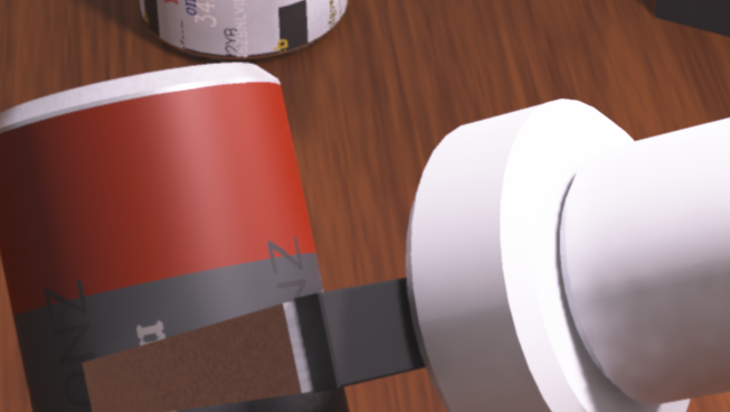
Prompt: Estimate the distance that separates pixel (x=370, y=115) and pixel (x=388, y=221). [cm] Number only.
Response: 5.9

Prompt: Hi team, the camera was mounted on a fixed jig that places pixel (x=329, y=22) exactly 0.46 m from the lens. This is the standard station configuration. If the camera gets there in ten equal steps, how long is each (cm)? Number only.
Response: 4.6

